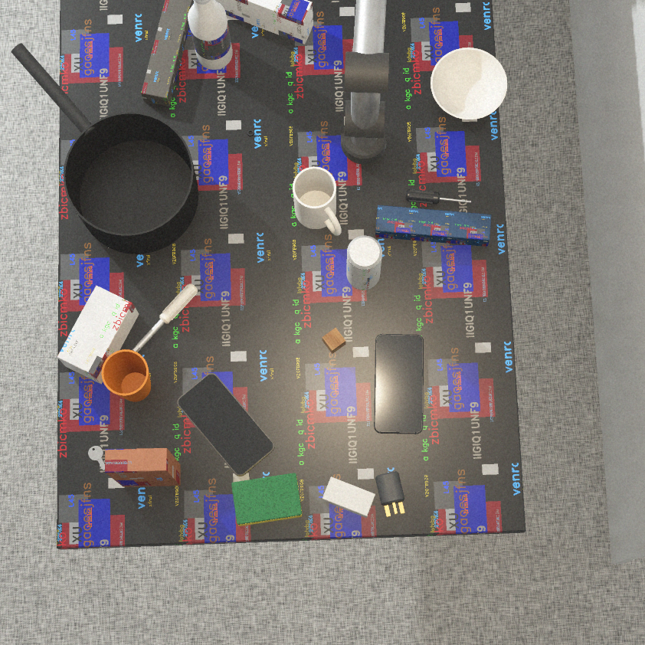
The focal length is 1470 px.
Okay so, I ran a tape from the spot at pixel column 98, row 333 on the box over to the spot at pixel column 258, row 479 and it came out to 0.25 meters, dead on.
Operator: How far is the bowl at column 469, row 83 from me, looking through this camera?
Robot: 1.83 meters
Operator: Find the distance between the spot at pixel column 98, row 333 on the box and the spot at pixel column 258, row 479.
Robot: 0.25 meters
